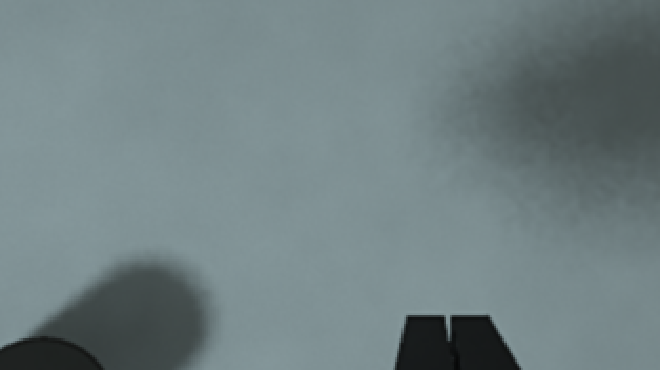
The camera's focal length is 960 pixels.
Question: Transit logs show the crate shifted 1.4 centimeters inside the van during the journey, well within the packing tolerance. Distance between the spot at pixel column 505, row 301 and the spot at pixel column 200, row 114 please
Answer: Straight line: 10 centimeters.

